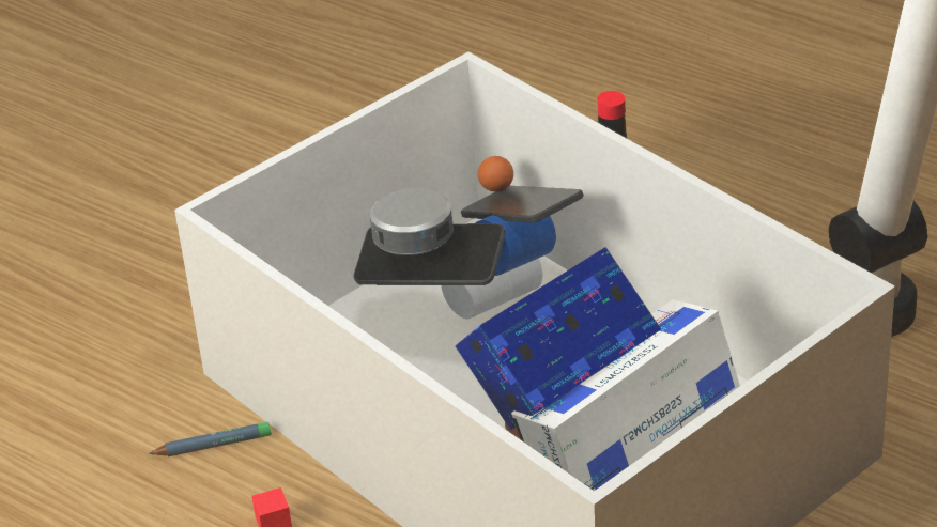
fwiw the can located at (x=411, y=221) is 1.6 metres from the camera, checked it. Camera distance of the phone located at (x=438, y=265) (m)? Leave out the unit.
1.6
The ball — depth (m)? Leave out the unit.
1.7
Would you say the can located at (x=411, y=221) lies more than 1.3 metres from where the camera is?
Yes.
